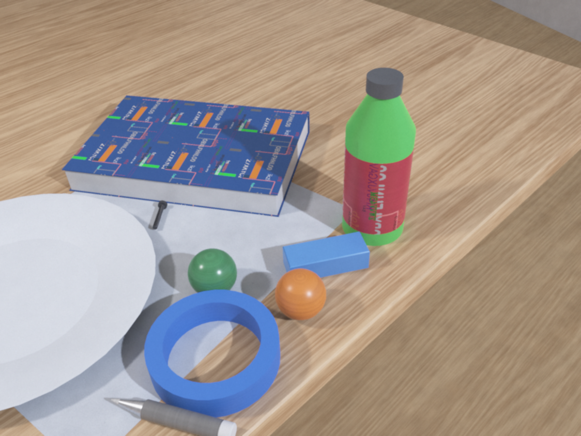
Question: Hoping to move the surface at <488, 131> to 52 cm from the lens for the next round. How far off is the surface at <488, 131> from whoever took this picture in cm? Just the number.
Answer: 69

